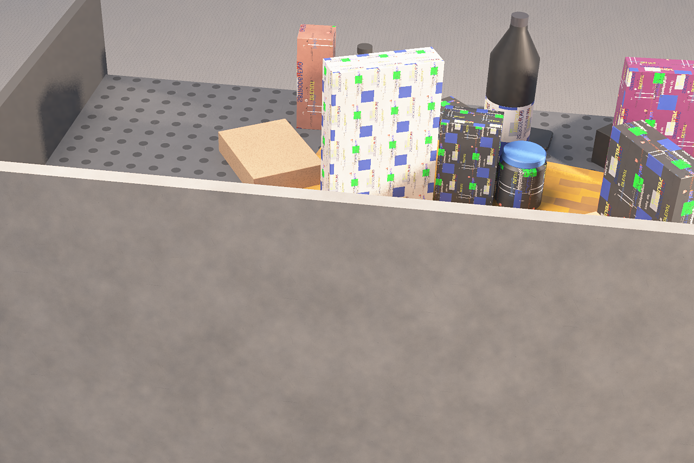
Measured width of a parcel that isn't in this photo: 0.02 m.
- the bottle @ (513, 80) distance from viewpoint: 1.98 m.
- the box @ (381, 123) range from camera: 1.89 m.
